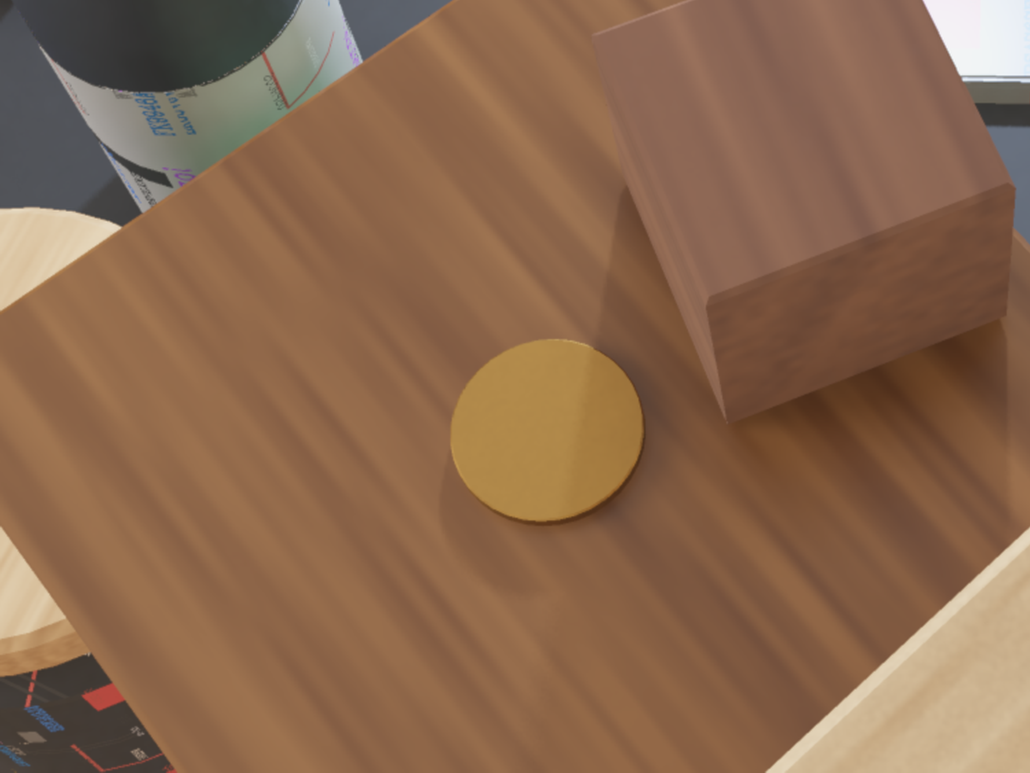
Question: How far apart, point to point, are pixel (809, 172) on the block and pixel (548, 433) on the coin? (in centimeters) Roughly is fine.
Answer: 4 centimeters

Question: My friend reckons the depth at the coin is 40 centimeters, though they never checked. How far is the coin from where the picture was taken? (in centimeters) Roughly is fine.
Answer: 27 centimeters

